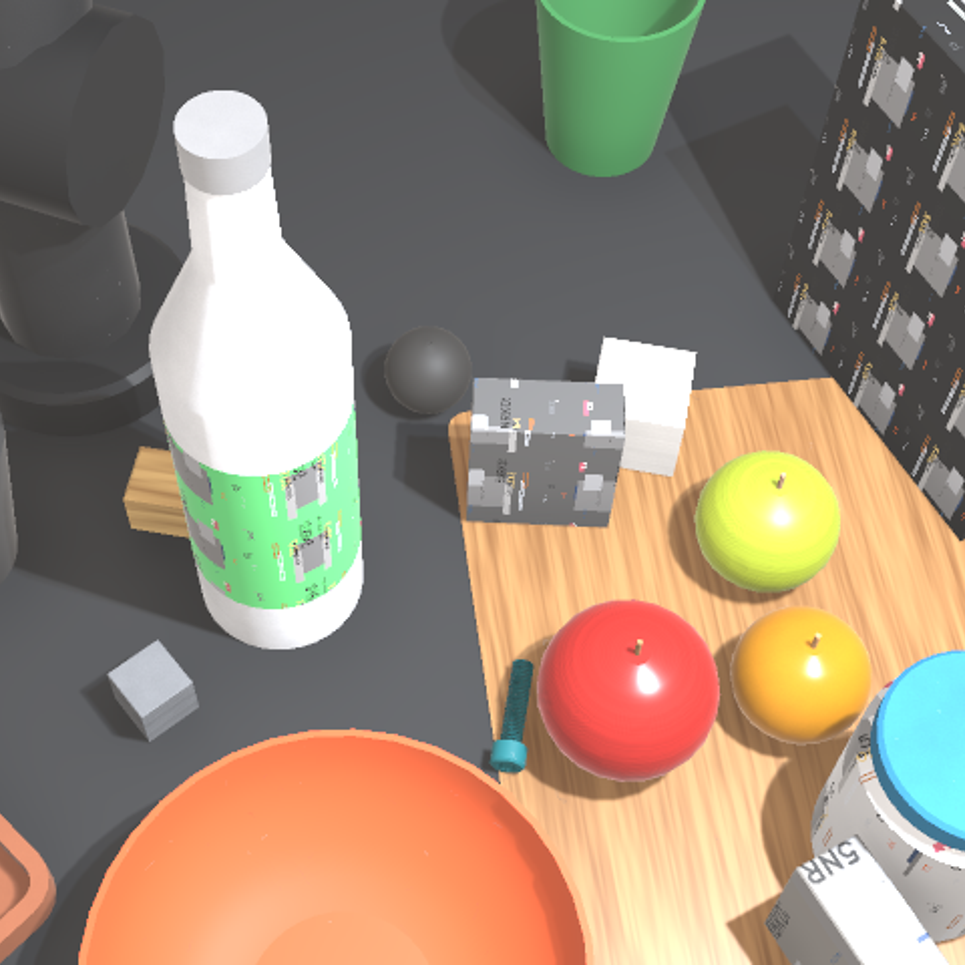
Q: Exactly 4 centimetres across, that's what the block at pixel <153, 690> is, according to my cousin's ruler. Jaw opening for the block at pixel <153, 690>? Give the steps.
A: True size ≈ 4.0 cm (from the question)
Answer: 4.0 cm
